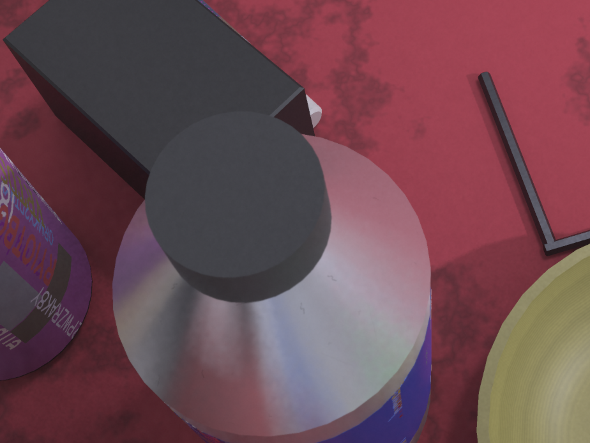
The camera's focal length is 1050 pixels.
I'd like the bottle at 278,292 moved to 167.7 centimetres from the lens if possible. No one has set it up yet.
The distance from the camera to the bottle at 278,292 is 17.8 centimetres.
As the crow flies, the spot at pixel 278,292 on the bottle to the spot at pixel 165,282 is 2.5 centimetres.
